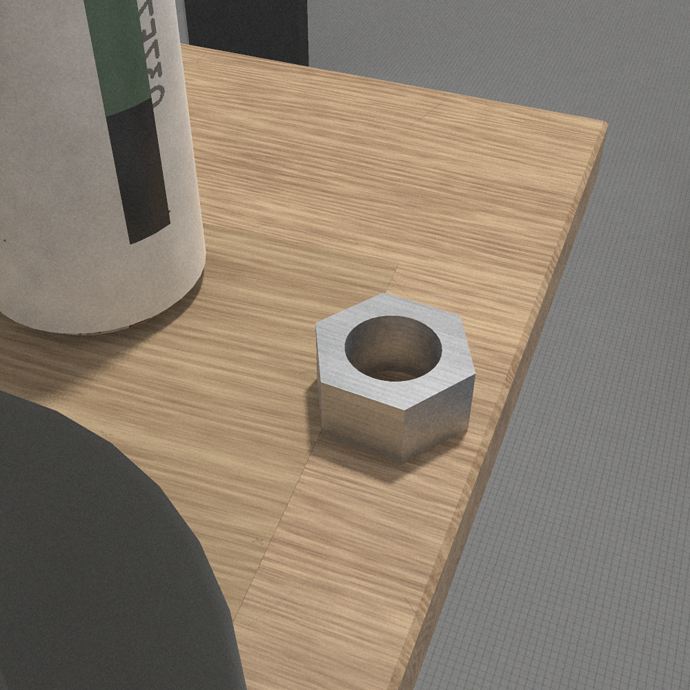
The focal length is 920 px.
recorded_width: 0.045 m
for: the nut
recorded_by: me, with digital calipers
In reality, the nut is 0.045 m wide.
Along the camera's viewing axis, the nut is 0.255 m out.
